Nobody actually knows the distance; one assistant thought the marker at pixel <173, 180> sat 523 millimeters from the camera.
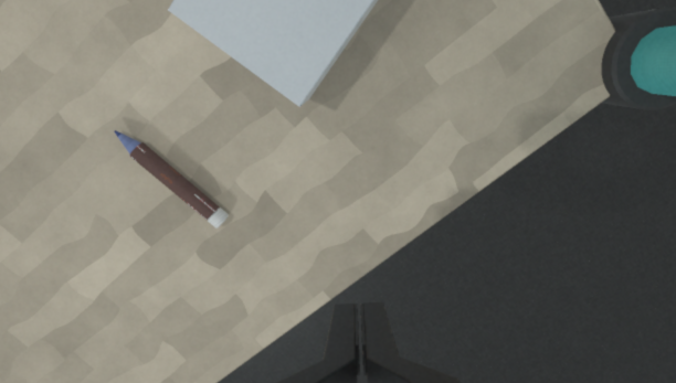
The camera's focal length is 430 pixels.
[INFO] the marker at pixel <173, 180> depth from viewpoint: 429 millimeters
